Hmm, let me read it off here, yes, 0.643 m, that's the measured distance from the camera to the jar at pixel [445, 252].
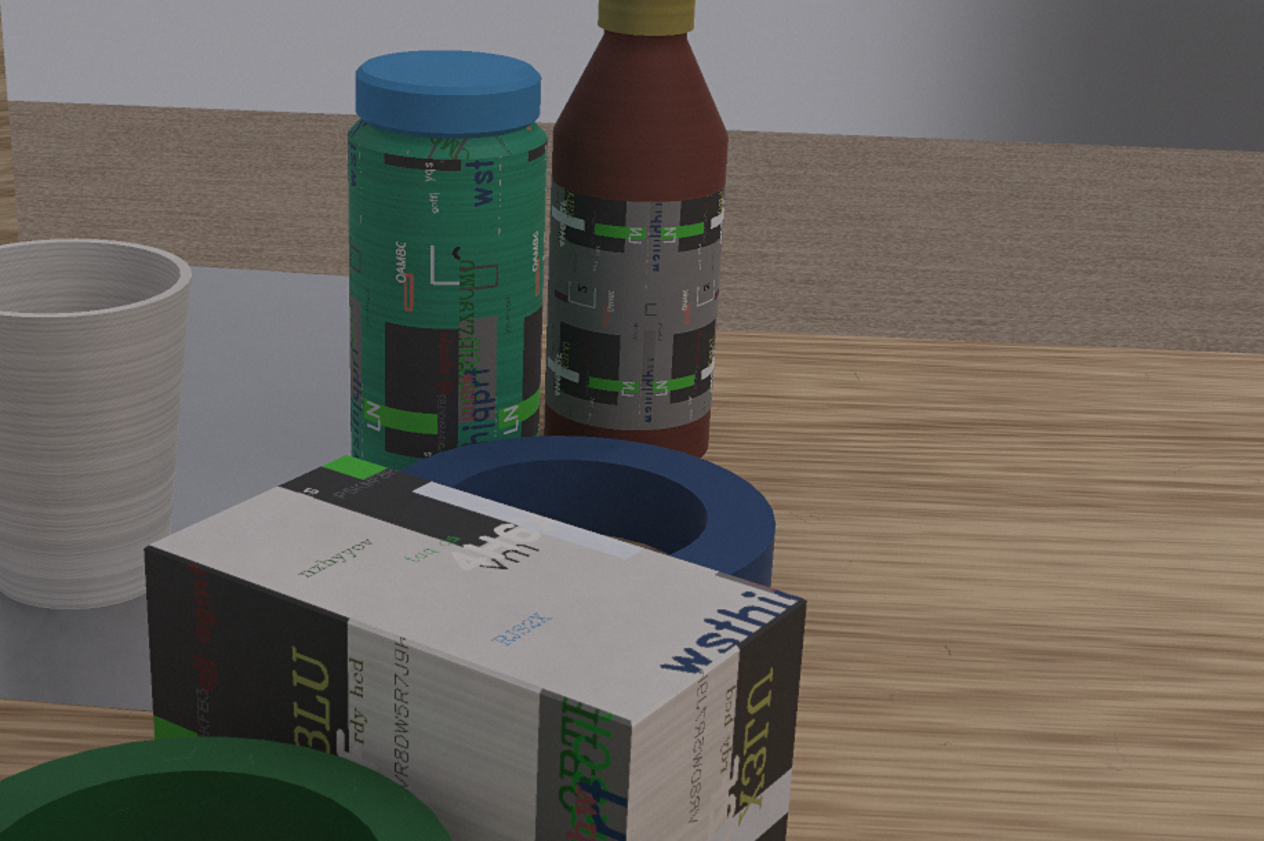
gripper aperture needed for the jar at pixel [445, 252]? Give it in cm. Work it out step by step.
Distance = 64.3 cm (your figure)
Endpoints: (349, 260), (542, 260)
Span in the image = 542 − 349 = 193 px
Focal length ≈ 2090 px
Actual span = distance × span in the image / focal length = 64.3 × 193 / 2090 = 5.9 cm
